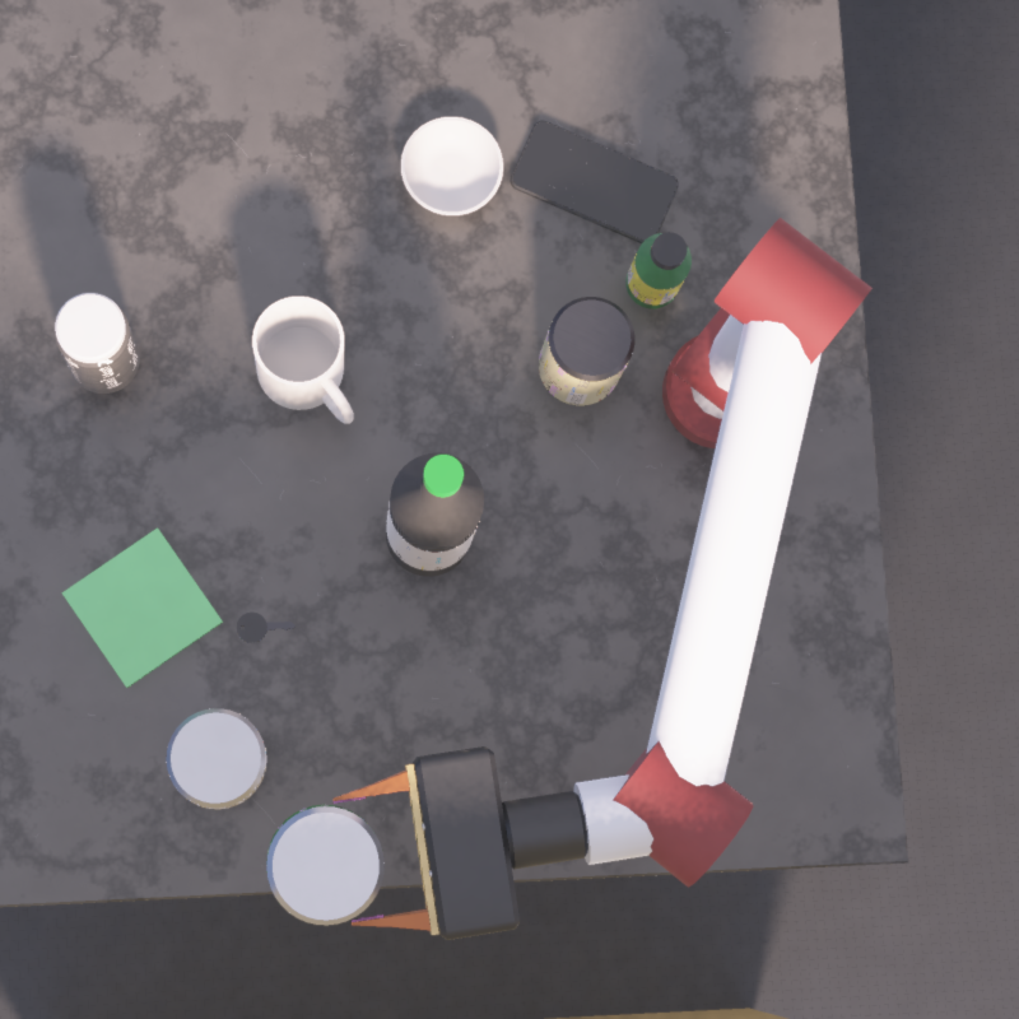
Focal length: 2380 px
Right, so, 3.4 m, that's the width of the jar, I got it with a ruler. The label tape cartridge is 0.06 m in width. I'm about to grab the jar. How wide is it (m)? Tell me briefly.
It looks closer to 0.06 m, so I'd double-check that 3.4 m.

